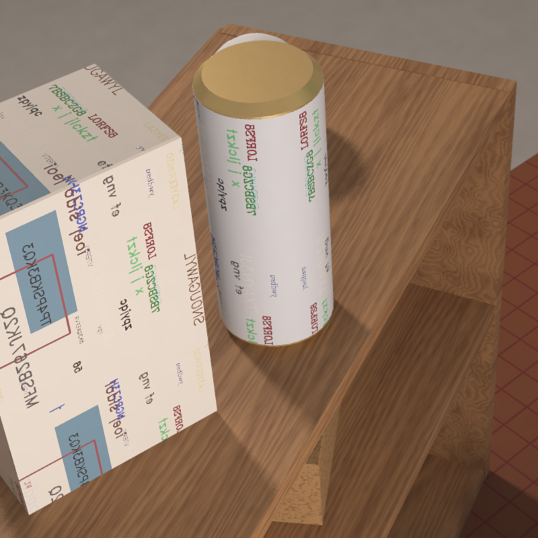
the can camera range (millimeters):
545
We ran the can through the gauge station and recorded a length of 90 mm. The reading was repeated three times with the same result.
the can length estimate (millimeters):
90
